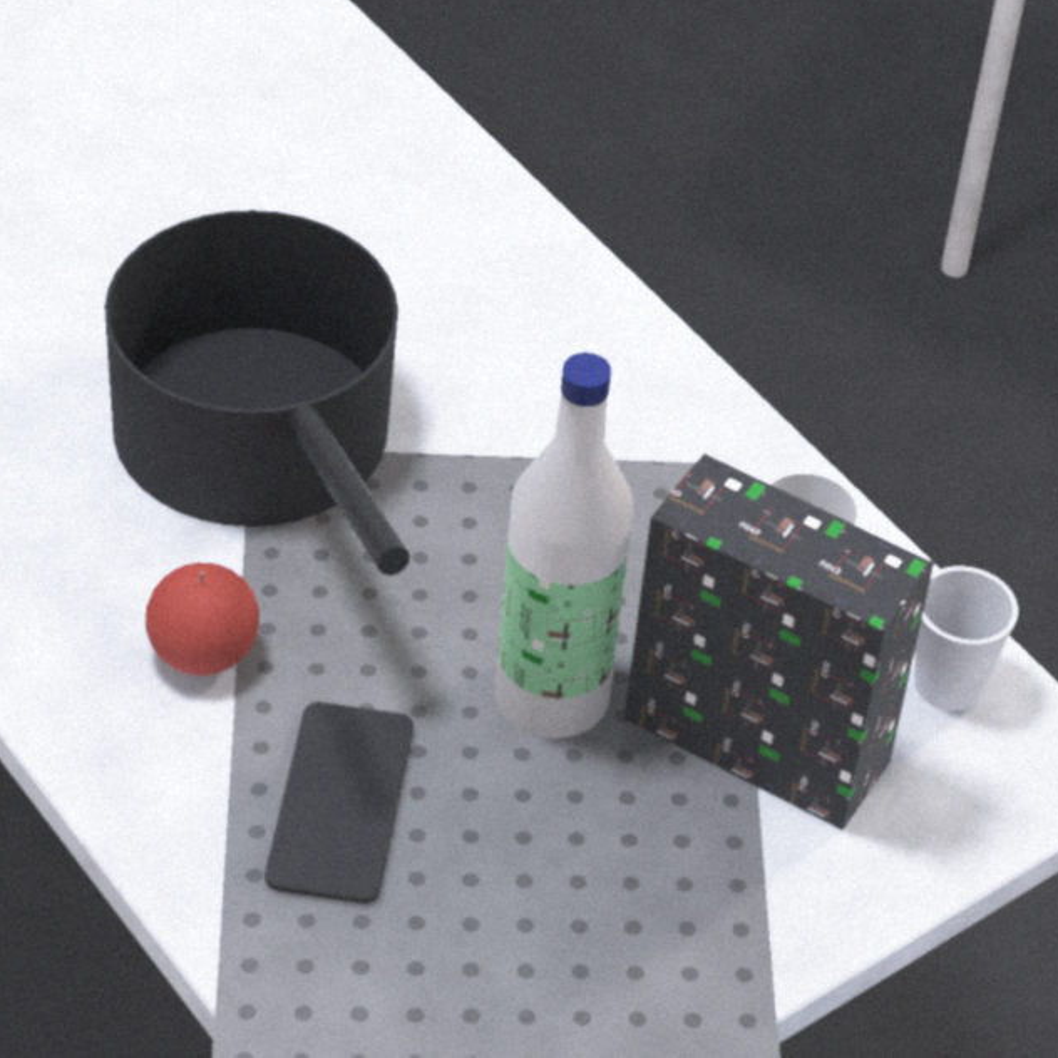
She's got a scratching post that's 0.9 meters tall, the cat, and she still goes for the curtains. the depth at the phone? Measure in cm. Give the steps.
Physical size ~ 7.2 cm
Edges: (285, 791), (396, 814)
Size in pixels = sqrt((396 - 285)**2 + (814 - 791)**2) = 113 px
Focal length ~ 3350 px
Distance from the camera = focal length * physical size / size in pixels = 3350 * 7.2 / 113 = 213.5 cm
